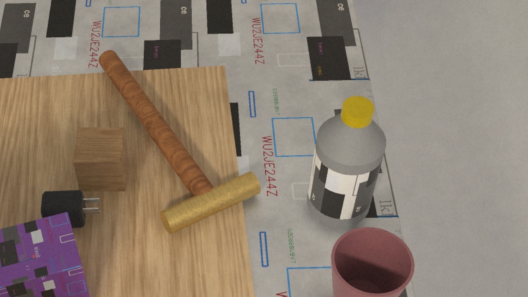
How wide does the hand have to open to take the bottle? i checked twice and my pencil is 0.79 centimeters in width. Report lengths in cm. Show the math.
Depth ≈ 76.9 cm
Edges: (314, 153), (379, 169)
Apparent size = √((379 − 314)² + (169 − 153)²) = 67 px
Focal length ≈ 780 px
Real size = depth × apparent size / focal length = 76.9 × 67 / 780 = 6.6 cm
